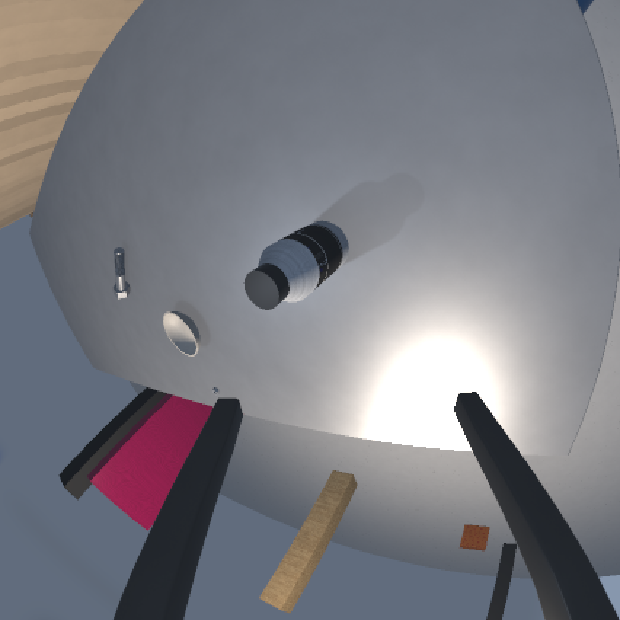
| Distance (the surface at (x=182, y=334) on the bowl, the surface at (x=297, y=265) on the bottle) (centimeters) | 35 |
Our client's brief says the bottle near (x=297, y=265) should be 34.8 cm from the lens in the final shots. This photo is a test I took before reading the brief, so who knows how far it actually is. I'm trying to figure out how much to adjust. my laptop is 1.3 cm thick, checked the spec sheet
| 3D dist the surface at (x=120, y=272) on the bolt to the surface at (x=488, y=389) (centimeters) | 59.3 |
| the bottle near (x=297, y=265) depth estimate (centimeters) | 20.8 |
